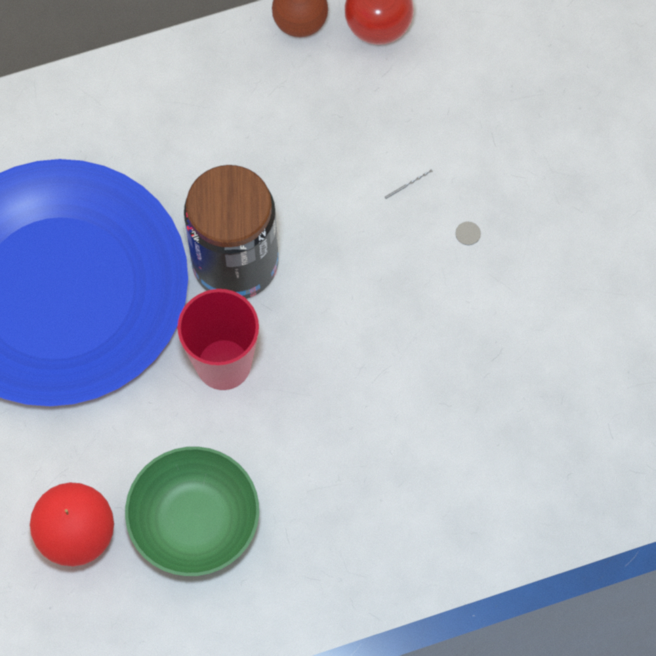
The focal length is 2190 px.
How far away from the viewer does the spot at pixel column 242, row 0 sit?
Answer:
9.4 feet
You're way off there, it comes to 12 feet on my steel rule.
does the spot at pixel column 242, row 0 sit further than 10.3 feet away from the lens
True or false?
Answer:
True
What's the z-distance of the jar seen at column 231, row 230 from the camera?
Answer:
8.3 feet
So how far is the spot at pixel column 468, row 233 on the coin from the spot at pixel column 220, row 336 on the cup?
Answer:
1.1 feet
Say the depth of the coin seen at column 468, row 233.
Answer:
8.9 feet
